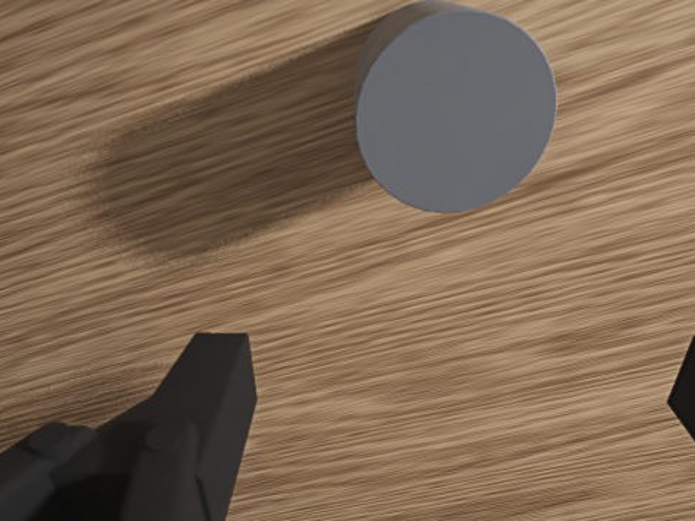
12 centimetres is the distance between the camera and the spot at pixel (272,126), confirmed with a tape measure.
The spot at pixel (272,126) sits 12 centimetres from the camera.
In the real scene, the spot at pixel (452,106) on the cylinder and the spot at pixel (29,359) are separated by 15 centimetres, point to point.
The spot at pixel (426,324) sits 14.9 centimetres from the camera.
